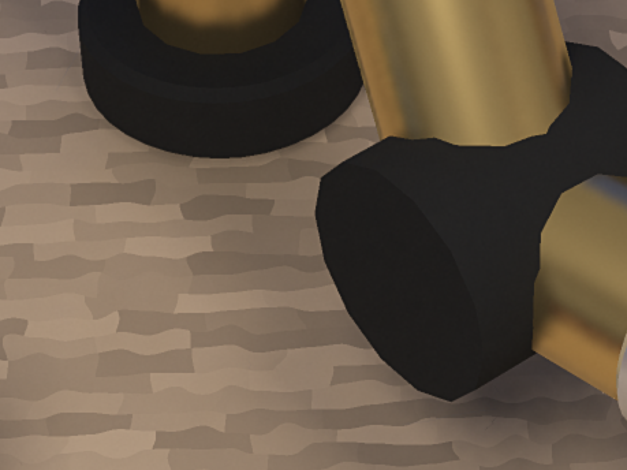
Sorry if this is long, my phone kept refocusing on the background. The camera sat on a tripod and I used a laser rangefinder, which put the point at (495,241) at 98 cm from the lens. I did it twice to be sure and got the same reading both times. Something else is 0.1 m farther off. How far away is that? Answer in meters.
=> 1.08
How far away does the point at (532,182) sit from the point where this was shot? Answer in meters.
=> 0.99
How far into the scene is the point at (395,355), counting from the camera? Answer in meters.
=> 1.035
